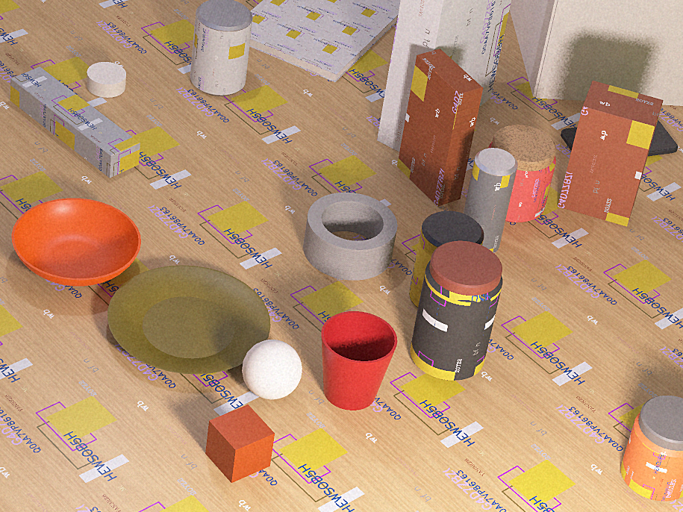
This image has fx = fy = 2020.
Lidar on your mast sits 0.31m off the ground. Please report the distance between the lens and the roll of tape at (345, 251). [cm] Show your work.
Physical size: about 10.7 cm
Endpoints: (305, 228), (393, 243)
Apparent size = sqrt((393 - 305)^2 + (243 - 228)^2) = 89 px
Distance from the camera = focal length * physical size / apparent size = 2020 * 10.7 / 89 = 242.9 cm
